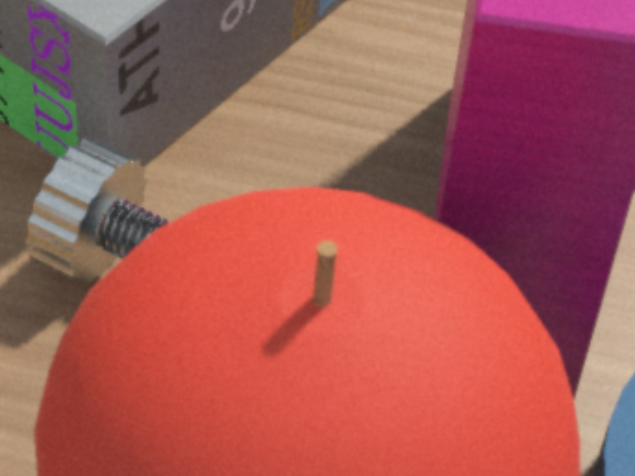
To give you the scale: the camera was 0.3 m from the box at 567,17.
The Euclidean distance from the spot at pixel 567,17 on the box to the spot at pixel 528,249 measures 0.054 m.
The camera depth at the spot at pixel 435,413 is 0.273 m.
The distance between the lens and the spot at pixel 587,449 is 0.365 m.
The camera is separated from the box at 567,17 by 0.3 m.
